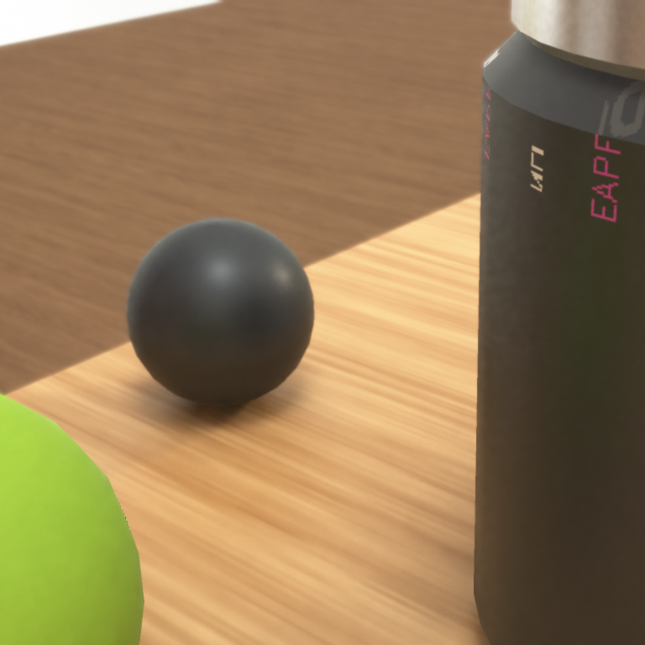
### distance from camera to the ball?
Approx. 24.3 centimetres.

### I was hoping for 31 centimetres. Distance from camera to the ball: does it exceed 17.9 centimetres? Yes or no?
Yes.

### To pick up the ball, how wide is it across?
Approx. 3.9 centimetres.

